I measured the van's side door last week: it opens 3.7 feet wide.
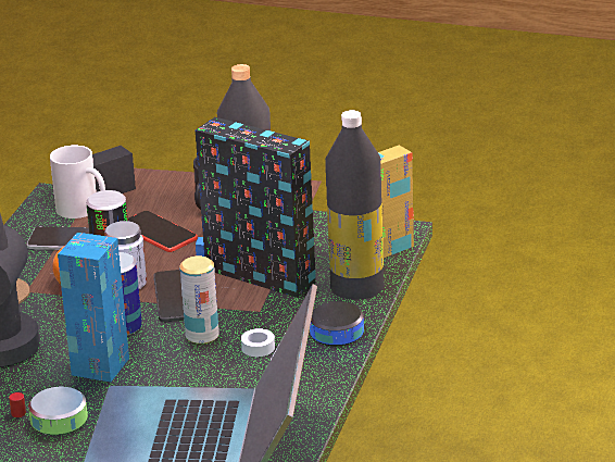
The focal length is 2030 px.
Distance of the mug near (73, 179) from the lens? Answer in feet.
~11.6 feet
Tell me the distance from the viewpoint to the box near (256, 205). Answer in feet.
~10.7 feet
